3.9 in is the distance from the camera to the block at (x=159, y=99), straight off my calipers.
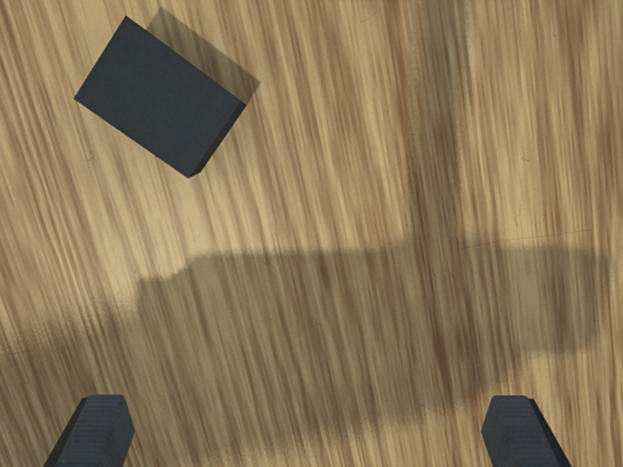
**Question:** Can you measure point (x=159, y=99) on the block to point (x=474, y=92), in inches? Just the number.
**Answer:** 2.9

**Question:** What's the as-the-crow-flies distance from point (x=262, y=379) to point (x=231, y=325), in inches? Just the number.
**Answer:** 0.7

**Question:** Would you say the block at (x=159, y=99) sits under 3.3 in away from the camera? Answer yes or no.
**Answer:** no

